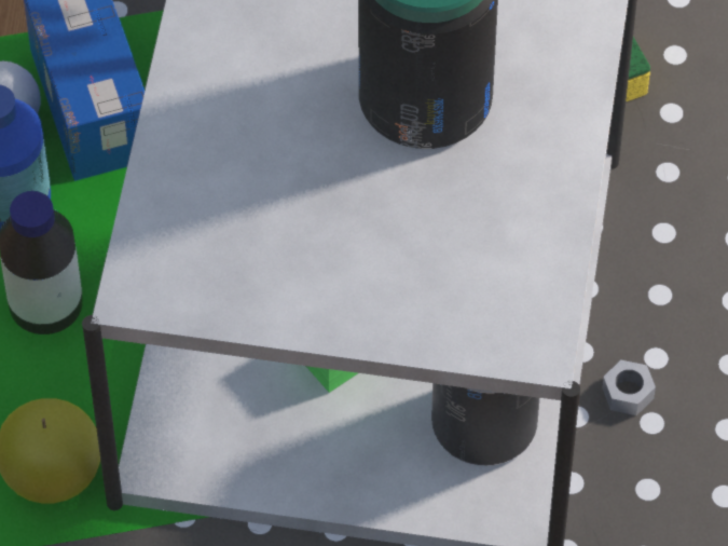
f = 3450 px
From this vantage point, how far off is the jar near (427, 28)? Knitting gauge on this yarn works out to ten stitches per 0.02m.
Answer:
2.14m
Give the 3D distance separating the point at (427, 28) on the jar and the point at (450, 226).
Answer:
0.15m
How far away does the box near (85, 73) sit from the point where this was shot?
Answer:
2.5m
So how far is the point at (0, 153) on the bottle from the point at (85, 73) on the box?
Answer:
0.1m
